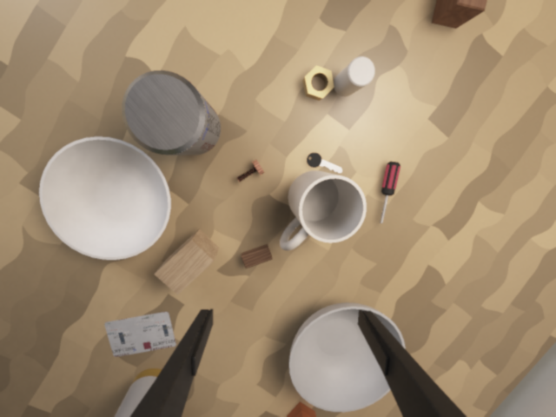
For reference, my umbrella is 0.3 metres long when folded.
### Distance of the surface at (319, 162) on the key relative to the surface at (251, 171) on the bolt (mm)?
88

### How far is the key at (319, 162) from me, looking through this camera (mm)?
362

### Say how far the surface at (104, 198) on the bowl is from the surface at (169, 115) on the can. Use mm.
186

